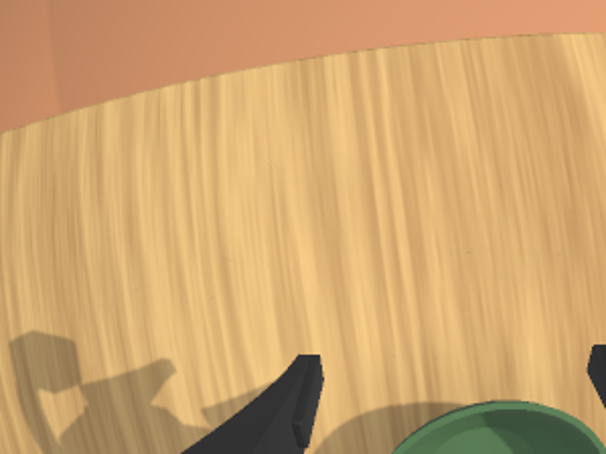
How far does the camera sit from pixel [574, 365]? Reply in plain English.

Roughly 180mm.

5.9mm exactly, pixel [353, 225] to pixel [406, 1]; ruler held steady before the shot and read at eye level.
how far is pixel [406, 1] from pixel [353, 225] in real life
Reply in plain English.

About 931mm, going by the photo. Is 5.9mm a typo?

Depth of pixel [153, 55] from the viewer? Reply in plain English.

Looks like 1077mm.

